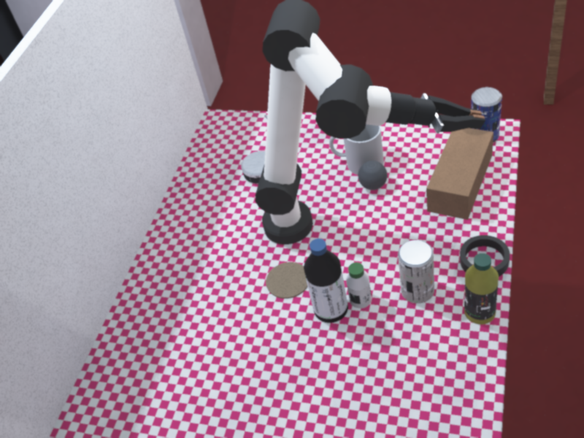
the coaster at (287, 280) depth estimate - 153.2 cm
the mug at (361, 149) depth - 165 cm
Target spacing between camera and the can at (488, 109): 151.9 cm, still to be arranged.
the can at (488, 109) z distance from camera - 163.2 cm
